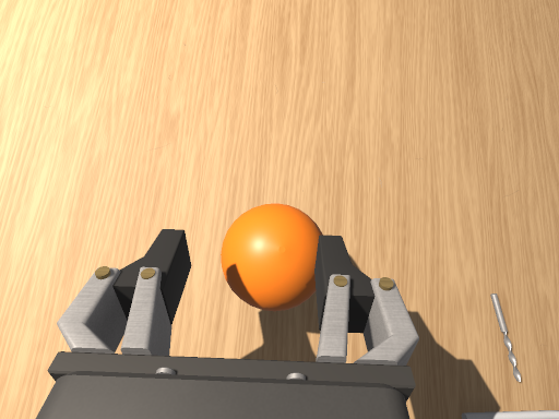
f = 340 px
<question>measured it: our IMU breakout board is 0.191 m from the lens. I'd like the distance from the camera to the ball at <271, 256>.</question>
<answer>That's 0.152 m.</answer>
